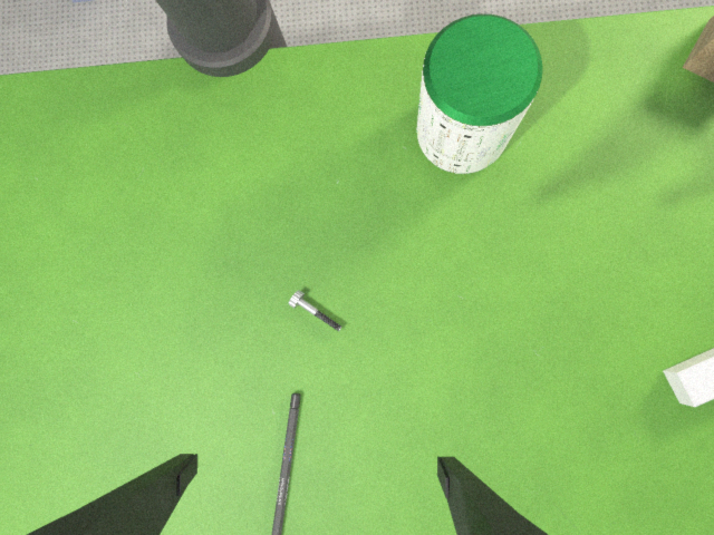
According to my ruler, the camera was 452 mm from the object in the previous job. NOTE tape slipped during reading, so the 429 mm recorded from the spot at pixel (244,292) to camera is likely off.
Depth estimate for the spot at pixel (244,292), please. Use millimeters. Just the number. 437
